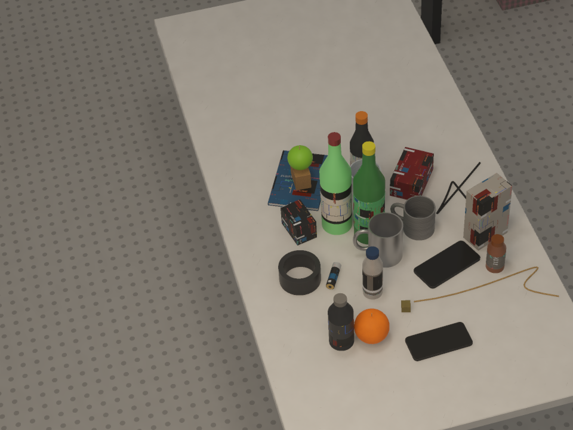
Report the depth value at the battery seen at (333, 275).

3.19 meters

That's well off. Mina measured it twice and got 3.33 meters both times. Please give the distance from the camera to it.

3.33 meters

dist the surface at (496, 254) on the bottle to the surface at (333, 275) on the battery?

0.4 meters

